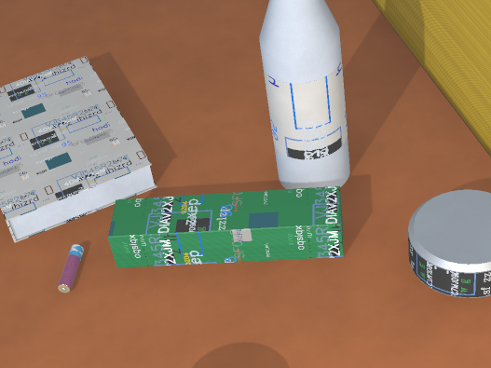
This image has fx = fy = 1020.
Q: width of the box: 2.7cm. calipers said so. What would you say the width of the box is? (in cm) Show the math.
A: Real size ≈ 2.7 cm (as stated)
So the width is 2.7 cm.
